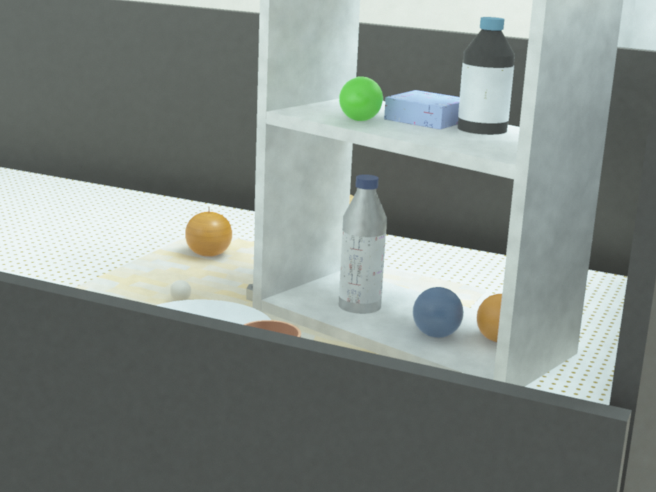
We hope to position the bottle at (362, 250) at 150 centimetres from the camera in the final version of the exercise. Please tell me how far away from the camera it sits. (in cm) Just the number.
142.7
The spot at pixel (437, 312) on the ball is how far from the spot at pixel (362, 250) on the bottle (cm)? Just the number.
14.4
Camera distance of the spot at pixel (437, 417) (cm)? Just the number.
80.9
